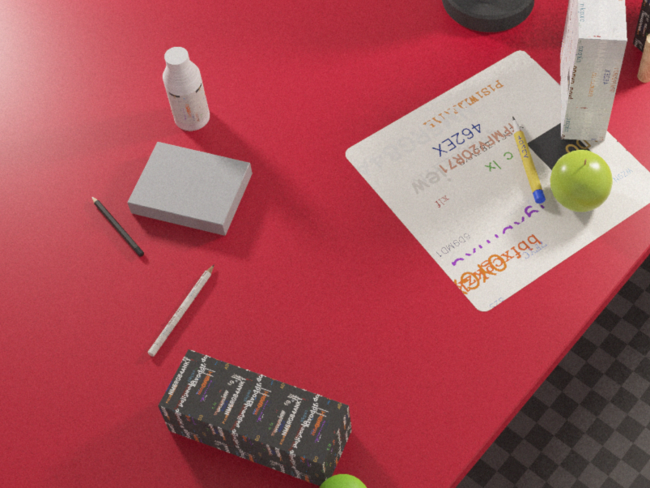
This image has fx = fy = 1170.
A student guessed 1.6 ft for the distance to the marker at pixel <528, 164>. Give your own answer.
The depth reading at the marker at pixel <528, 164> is 5.1 ft.
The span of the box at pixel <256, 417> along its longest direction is 0.7 ft.
